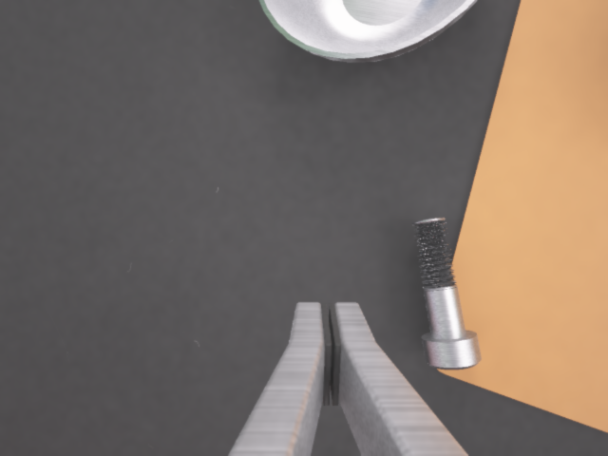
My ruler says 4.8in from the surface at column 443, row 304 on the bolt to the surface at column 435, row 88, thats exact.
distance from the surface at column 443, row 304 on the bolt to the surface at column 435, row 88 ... 4.8in
